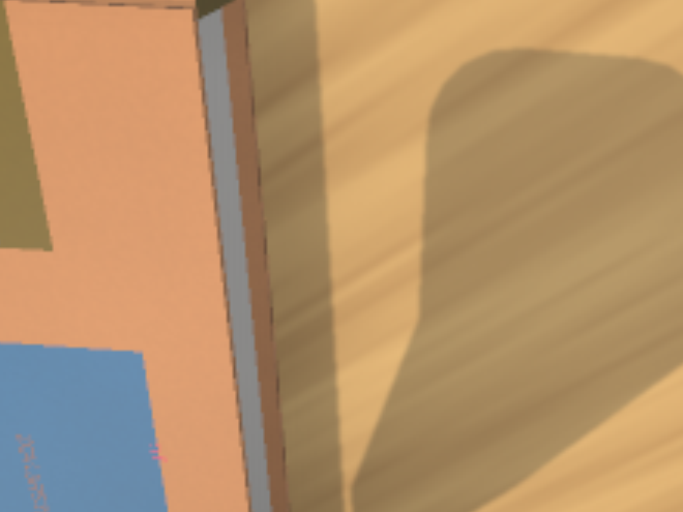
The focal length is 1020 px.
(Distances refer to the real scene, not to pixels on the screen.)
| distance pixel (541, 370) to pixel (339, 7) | 4.2 centimeters. |
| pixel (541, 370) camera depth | 10.8 centimeters. |
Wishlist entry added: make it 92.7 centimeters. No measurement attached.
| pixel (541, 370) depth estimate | 10.8 centimeters. |
